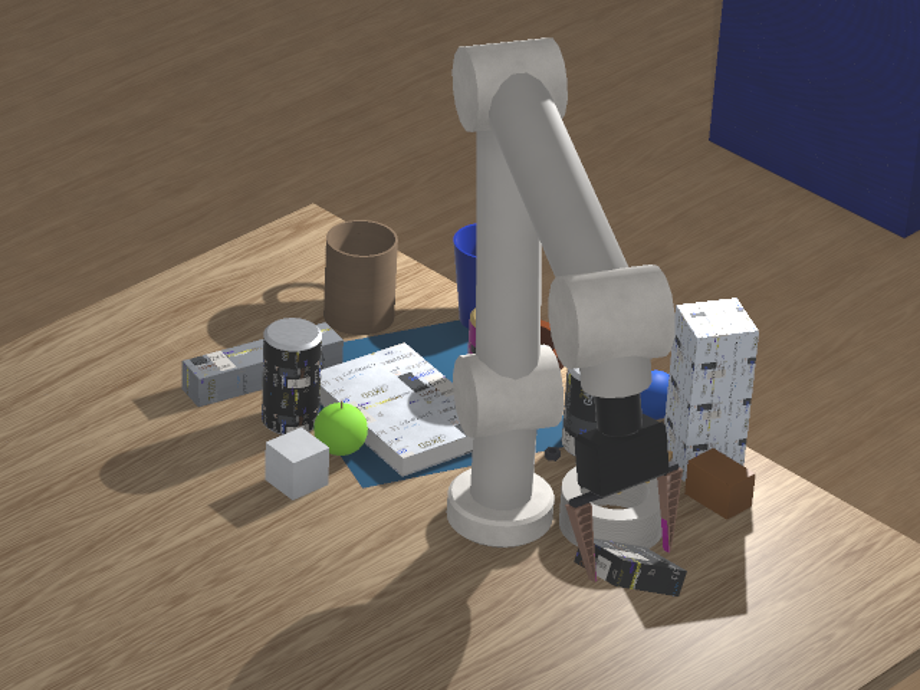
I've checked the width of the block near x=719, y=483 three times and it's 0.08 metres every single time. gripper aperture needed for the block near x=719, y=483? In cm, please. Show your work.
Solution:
Actual span = 8.0 cm (as stated)
So the width is 8.0 cm.
